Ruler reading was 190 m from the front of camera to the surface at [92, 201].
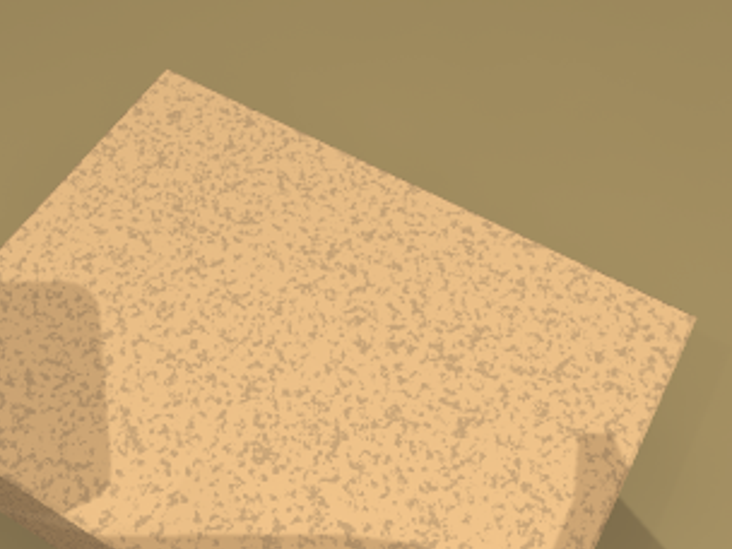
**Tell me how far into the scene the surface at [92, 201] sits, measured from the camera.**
About 189 millimetres, going by the photo. Is 190 m a typo?

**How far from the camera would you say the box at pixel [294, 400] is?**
169 millimetres.

